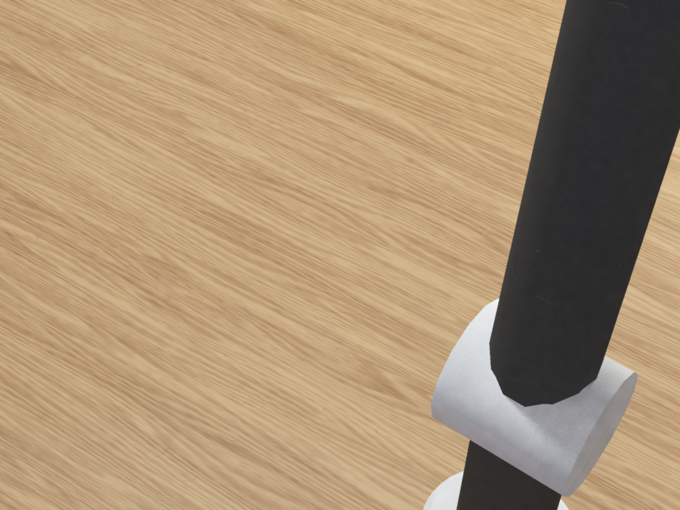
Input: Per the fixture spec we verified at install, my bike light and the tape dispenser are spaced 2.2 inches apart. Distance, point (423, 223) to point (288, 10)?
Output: 10.8 inches
